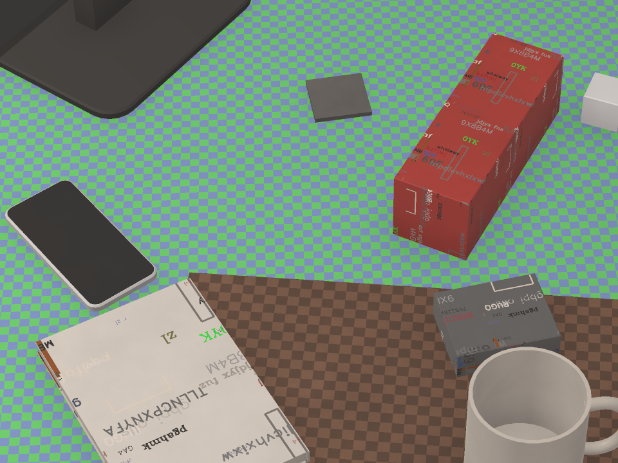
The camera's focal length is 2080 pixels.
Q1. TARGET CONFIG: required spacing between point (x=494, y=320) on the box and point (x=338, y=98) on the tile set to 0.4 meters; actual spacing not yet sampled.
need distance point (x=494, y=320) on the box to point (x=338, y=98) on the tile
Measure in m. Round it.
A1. 0.3

